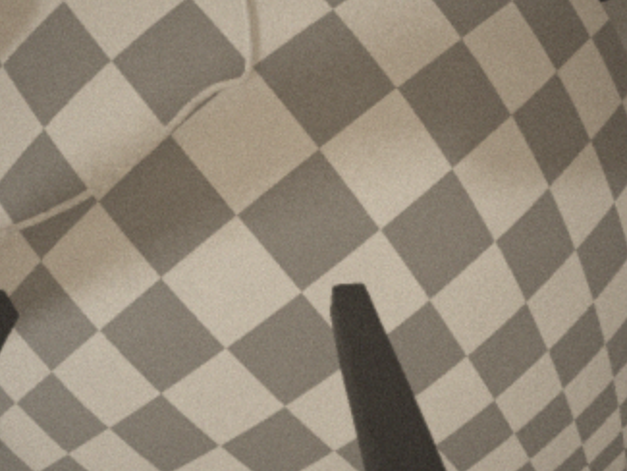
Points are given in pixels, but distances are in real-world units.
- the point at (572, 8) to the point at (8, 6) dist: 34.7 cm
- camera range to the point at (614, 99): 19.9 cm
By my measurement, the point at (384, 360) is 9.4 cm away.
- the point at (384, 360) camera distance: 9.4 cm
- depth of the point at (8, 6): 15 cm
